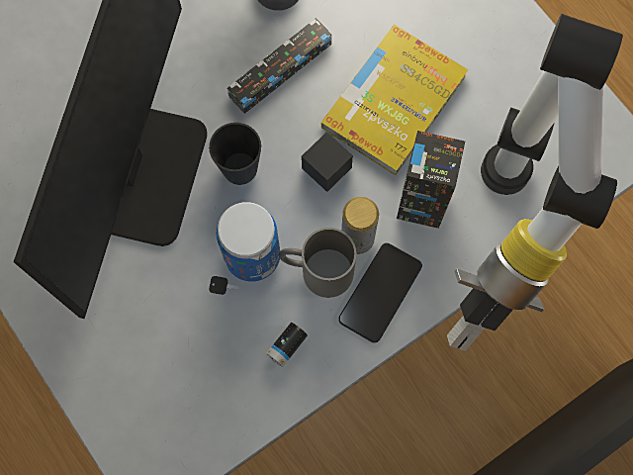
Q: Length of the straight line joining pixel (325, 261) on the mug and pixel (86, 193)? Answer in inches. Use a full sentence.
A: Measured in 3D, the distance from pixel (325, 261) on the mug to pixel (86, 193) is 16 inches.
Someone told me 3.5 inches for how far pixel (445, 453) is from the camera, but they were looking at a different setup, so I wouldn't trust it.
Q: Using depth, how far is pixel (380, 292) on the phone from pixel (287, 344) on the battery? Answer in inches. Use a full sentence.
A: Taking depth into account, pixel (380, 292) on the phone and pixel (287, 344) on the battery are 6.6 inches apart.
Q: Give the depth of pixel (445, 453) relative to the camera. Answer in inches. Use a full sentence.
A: In camera coordinates, pixel (445, 453) has a depth of 91 inches.
